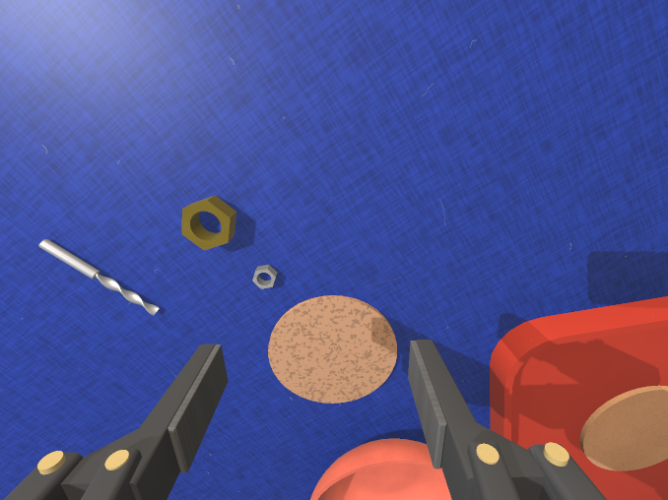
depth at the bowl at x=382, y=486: 10.8 in
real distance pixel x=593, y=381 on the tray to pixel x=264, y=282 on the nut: 9.9 in
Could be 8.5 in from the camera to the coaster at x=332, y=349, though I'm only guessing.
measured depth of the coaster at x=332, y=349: 8.7 in
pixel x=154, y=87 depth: 6.5 in
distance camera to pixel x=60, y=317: 8.4 in
